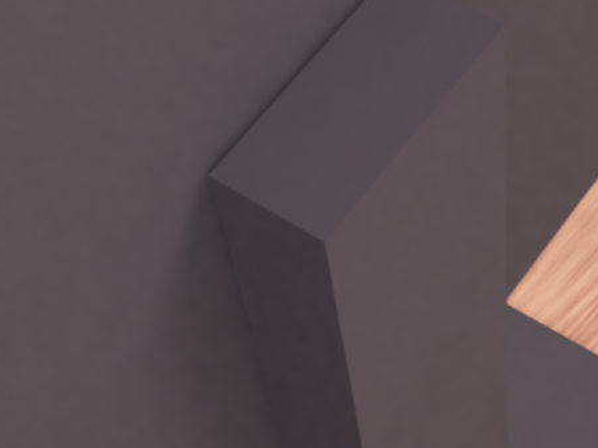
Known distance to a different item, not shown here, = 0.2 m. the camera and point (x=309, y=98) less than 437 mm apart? yes
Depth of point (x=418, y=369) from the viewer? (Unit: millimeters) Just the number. 339
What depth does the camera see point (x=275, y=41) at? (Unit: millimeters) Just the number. 276
